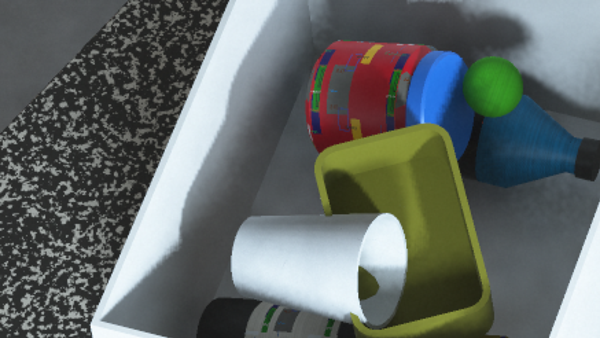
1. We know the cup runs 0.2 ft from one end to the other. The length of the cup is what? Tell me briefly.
The longest visible dimension of the cup is 0.2 ft.
